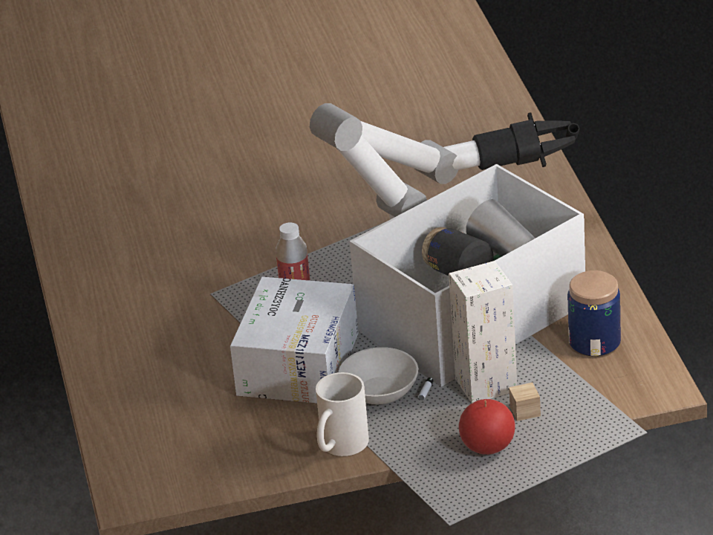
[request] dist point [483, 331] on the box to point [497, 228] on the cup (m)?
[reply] 0.22 meters
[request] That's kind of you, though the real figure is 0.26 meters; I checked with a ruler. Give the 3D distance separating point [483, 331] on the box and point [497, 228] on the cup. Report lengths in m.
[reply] It comes to 0.26 meters.
